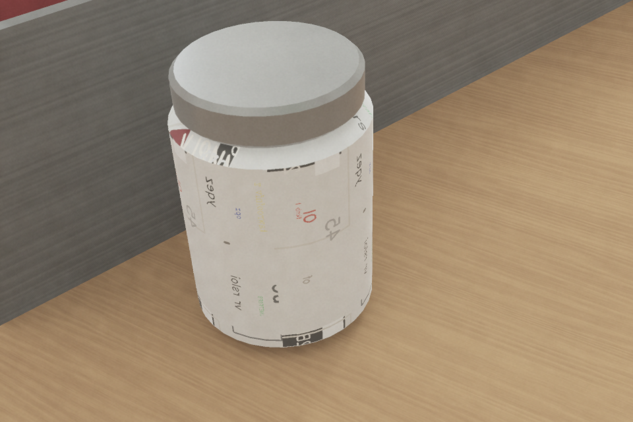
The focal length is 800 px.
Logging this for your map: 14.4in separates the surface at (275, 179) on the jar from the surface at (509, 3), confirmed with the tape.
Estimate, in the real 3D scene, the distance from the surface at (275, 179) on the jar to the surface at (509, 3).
14.4in
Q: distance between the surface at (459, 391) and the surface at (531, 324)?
2.5in
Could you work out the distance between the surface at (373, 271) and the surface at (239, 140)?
6.3in
